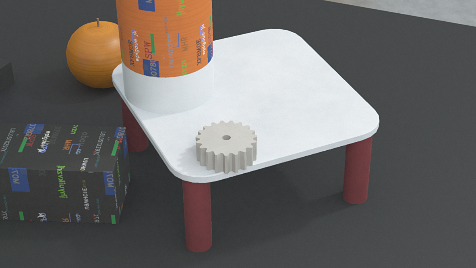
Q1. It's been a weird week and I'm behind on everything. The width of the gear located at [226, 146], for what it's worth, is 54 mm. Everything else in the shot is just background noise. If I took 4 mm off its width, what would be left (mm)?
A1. 50 mm

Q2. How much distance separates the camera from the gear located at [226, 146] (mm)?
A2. 860 mm

